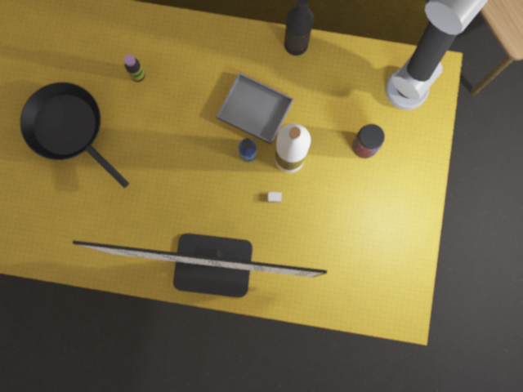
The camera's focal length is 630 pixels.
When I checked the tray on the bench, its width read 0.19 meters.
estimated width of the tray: 0.19 meters
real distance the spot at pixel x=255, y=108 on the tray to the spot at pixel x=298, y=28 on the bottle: 0.29 meters
